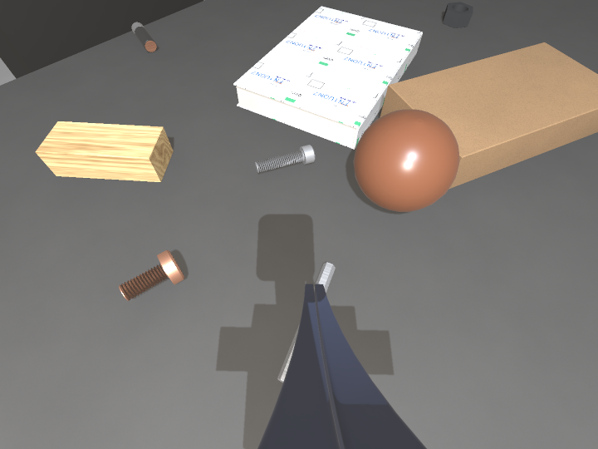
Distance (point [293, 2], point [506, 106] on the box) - 343 mm
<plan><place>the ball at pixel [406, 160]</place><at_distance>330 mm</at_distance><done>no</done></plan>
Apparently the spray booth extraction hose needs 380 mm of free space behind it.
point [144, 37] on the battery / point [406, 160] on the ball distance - 350 mm
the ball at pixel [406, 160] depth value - 205 mm
